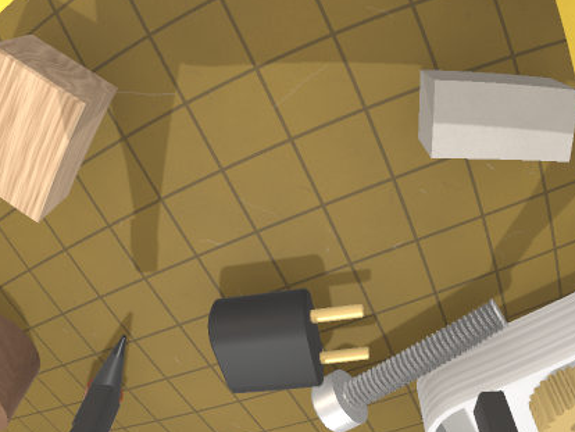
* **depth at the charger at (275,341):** 13.6cm.
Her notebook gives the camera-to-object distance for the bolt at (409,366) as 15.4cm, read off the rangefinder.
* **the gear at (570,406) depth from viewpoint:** 15.1cm.
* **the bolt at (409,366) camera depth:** 15.4cm.
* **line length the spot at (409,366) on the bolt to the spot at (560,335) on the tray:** 5.9cm.
